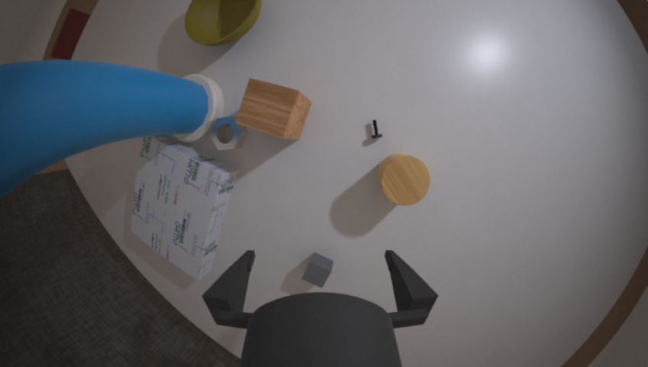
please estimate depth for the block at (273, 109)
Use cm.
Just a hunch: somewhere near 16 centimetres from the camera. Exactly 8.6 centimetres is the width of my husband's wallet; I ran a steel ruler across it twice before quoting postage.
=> approximately 20.9 cm
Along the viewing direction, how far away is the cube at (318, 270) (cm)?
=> approximately 26.9 cm
